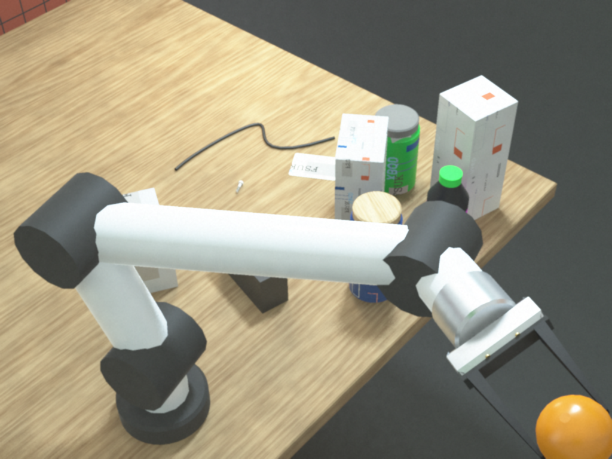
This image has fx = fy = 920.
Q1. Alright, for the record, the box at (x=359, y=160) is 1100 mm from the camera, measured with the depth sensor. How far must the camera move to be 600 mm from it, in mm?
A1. Going by the figure you gave, it's 500 mm.

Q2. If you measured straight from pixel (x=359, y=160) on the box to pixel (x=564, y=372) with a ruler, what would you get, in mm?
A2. Straight line: 920 mm.

